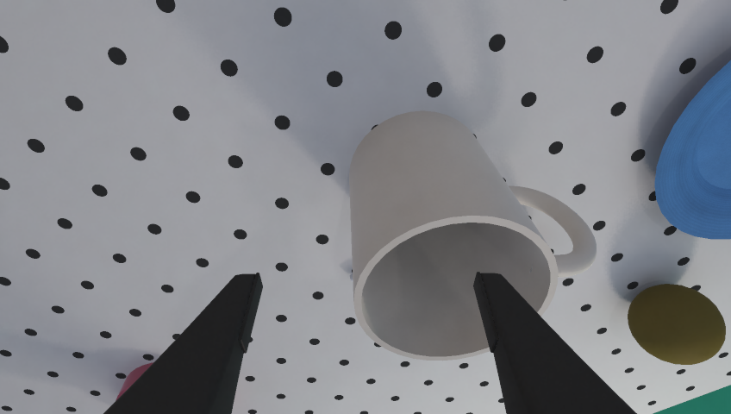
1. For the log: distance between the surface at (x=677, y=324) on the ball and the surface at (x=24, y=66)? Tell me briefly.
Around 414 millimetres, point to point.
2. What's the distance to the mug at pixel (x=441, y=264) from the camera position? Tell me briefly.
Close to 231 millimetres.
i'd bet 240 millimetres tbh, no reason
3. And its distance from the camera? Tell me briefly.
Looks like 231 millimetres.
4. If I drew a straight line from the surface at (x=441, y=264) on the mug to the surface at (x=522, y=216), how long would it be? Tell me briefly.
86 millimetres
